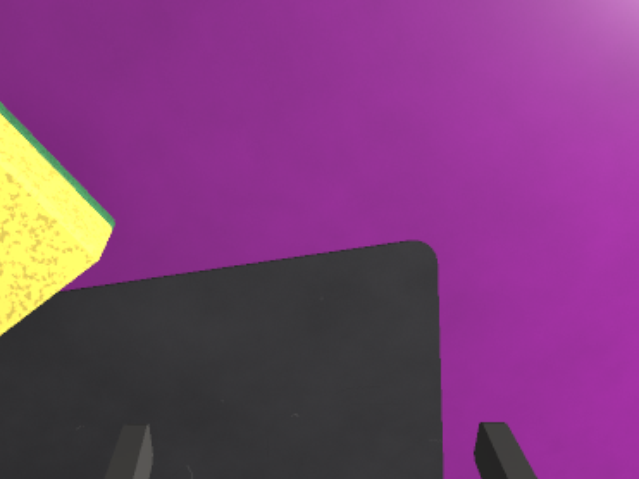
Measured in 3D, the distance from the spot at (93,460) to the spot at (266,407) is 0.091 m.
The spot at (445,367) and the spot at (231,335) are 0.103 m apart.
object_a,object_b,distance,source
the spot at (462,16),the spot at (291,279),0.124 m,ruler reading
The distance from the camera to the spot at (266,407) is 0.288 m.
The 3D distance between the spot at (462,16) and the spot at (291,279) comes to 0.124 m.
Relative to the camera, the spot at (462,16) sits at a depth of 0.223 m.
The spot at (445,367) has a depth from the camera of 0.292 m.
